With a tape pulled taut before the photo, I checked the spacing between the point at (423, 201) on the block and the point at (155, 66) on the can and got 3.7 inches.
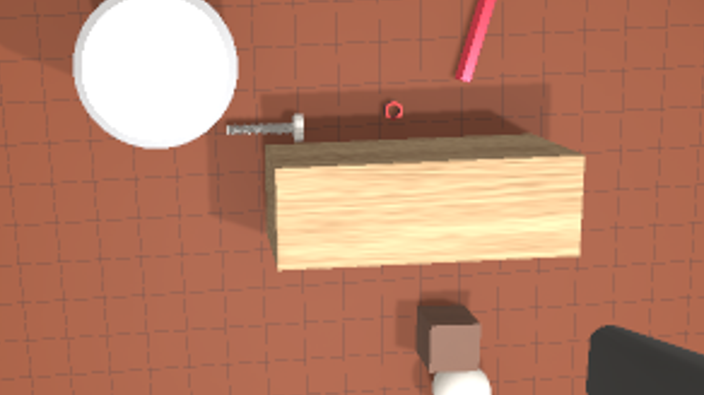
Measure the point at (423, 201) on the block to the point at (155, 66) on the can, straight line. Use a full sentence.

Measured point to point, the point at (423, 201) on the block and the point at (155, 66) on the can are 3.7 inches apart.

